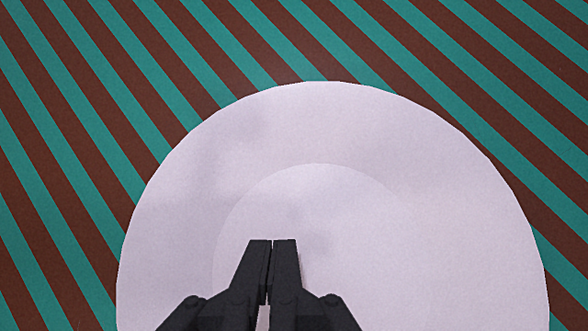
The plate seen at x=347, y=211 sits 15.6cm from the camera.
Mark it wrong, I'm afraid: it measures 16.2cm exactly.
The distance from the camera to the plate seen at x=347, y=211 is 16.2cm.
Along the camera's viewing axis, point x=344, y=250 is 15.8cm out.
